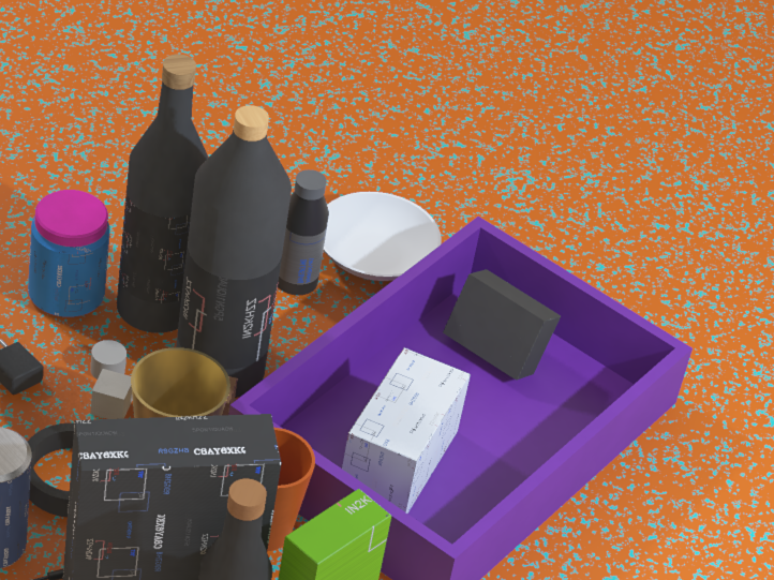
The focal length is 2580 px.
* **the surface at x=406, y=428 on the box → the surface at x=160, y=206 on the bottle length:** 0.31 meters
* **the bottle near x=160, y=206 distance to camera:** 2.4 meters
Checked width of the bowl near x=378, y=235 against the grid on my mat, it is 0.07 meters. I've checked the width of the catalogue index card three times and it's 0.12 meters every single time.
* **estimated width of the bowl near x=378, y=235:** 0.07 meters
